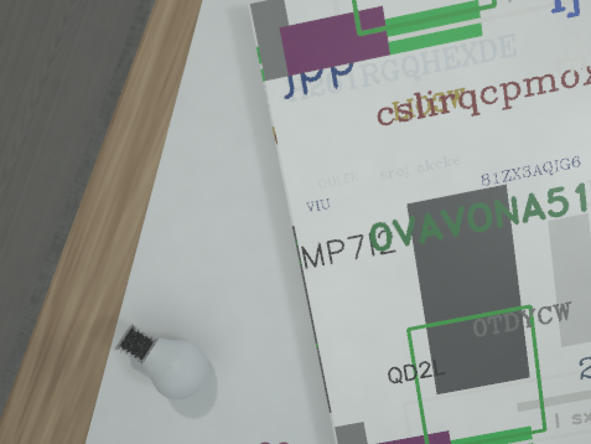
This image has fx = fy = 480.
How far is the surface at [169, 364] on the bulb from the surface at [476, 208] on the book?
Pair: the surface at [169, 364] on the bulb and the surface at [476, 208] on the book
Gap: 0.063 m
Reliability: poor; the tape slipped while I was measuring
0.152 m
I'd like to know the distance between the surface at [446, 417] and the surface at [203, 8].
0.218 m
